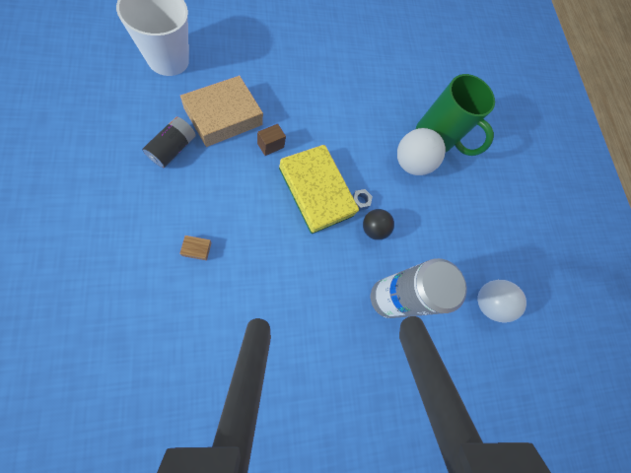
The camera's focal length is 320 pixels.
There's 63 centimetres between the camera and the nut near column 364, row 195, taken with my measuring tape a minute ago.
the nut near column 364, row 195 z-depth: 63 centimetres
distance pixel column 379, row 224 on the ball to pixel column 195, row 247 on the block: 31.7 centimetres
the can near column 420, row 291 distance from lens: 41.3 centimetres
